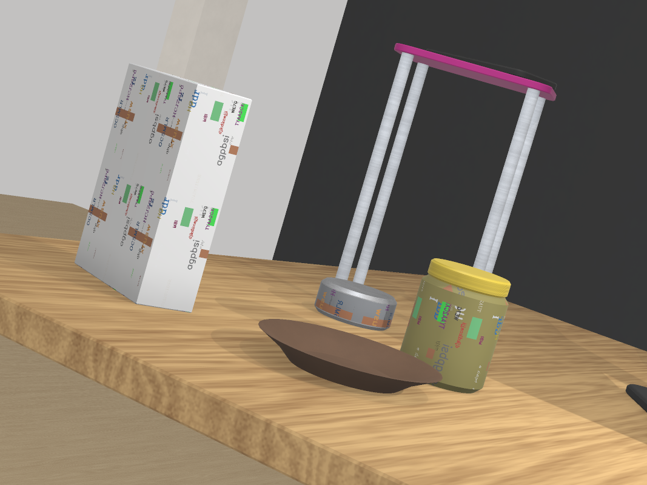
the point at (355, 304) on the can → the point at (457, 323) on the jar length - 22cm
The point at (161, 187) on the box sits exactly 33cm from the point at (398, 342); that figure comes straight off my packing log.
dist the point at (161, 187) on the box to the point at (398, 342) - 33cm
